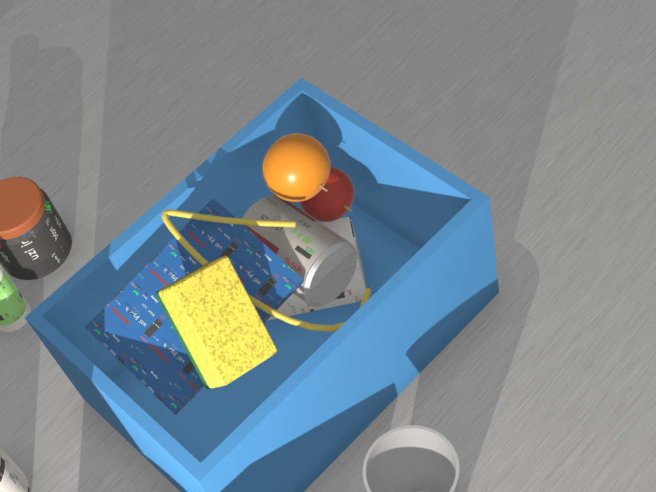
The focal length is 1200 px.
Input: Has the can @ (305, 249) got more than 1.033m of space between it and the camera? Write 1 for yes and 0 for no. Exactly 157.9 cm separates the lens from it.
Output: 1
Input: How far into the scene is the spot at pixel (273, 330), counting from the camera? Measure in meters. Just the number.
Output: 1.748
